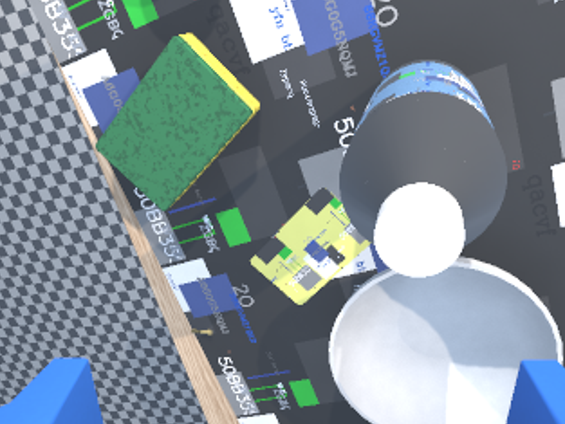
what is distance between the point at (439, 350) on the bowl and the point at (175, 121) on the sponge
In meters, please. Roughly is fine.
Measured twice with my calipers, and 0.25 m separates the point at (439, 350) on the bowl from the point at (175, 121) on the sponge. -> 0.25
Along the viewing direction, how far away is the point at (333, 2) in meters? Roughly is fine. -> 0.34
